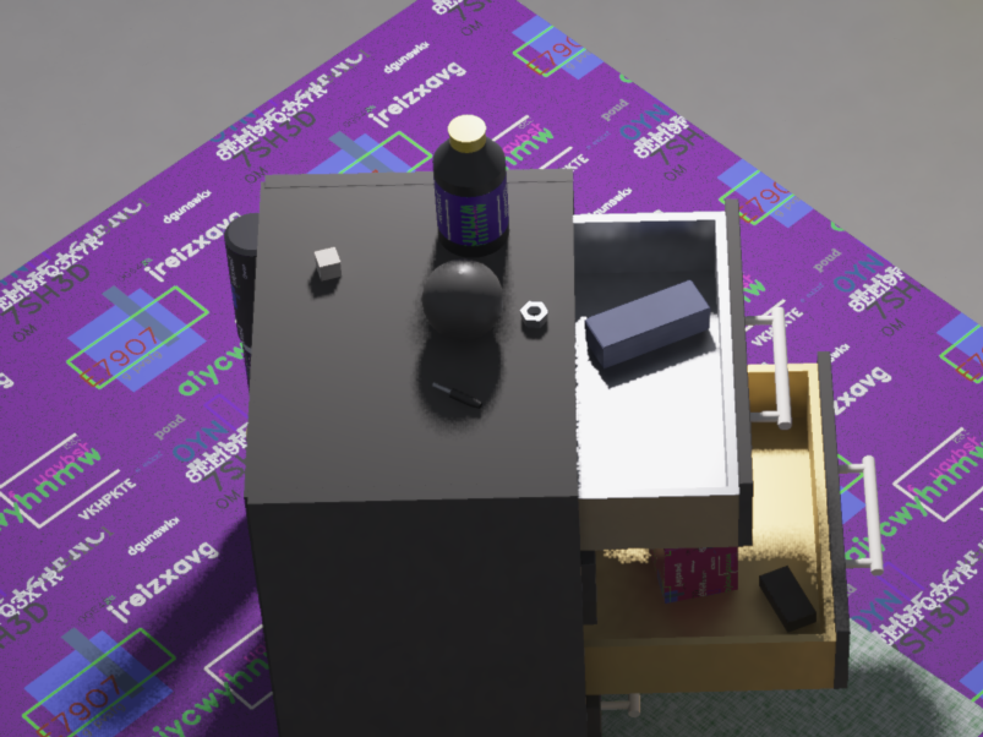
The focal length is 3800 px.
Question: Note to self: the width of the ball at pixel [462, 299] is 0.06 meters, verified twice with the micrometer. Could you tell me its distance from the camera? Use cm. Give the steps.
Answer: Real size = 6.0 cm (given)
Edge pixels: (422, 299), (502, 299)
Size in the image = 502 - 422 = 80 px
Depth = focal length · real size / size in the image = 3800 · 6.0 / 80 = 285.0 cm
